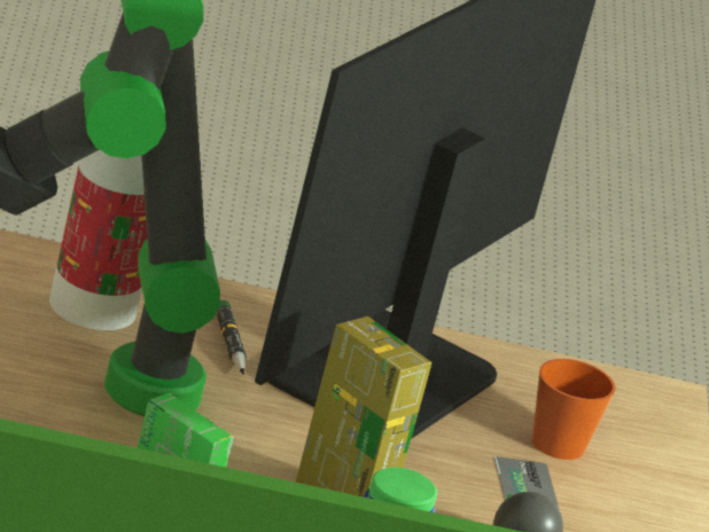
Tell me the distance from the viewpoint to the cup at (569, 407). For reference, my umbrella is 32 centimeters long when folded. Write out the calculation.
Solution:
Actual size ≈ 10.0 cm
Edges: (541, 450), (586, 362)
Apparent size = √((586 − 541)² + (450 − 362)²) = 99 px
Focal length ≈ 3930 px
Distance from the camera = focal length × actual size / apparent size = 3930 × 10.0 / 99 = 397.0 cm
